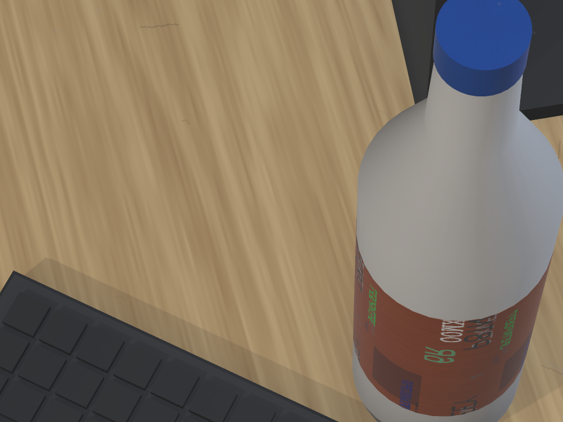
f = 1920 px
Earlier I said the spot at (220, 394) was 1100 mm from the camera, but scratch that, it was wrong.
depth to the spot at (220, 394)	848 mm
